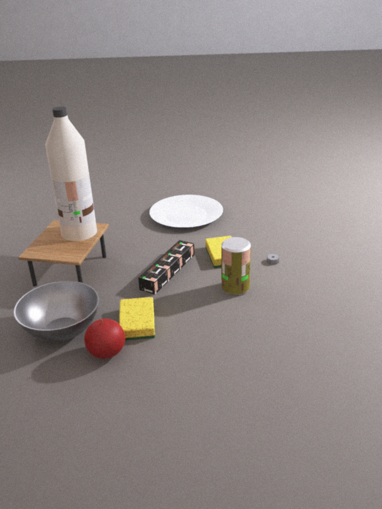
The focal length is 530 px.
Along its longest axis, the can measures 5 inches.
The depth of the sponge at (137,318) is 44 inches.
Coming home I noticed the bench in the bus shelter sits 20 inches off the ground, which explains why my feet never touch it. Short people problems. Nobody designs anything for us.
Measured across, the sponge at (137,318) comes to 3 inches.
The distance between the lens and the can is 47 inches.
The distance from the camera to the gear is 53 inches.
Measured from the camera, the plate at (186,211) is 63 inches away.
